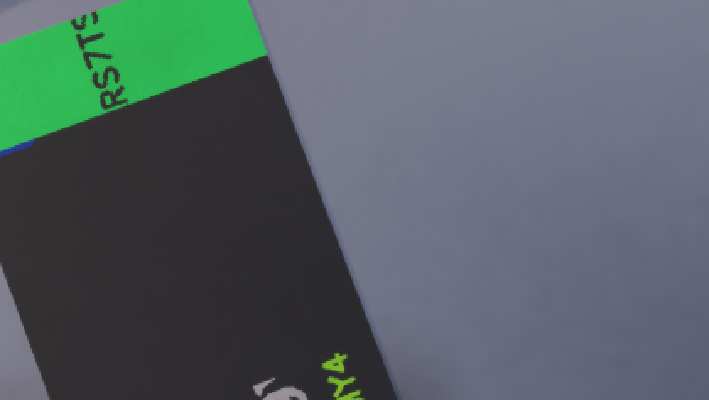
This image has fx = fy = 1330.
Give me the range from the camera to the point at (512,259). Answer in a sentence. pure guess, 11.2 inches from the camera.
The distance from the camera to the point at (512,259) is 9.2 inches.
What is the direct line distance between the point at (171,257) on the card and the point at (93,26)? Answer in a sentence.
The vector from the point at (171,257) on the card to the point at (93,26) has a length of 1.6 inches.
